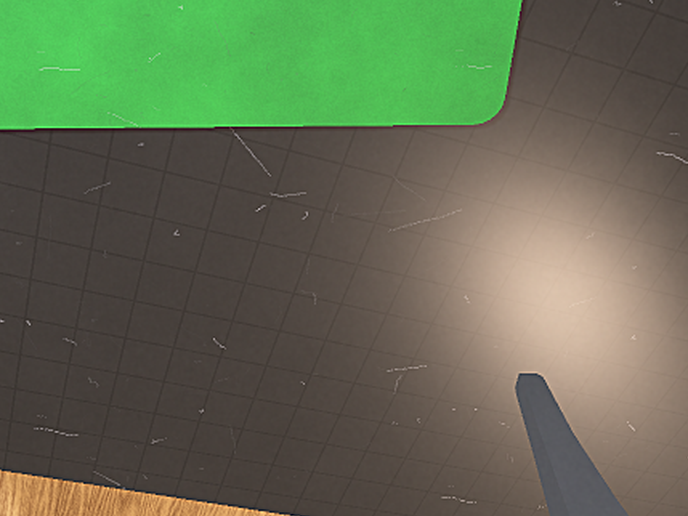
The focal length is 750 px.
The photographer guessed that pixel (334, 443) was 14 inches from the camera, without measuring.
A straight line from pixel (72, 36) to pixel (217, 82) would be 2.5 inches long.
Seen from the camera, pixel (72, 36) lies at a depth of 12.1 inches.
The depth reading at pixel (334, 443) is 18.4 inches.
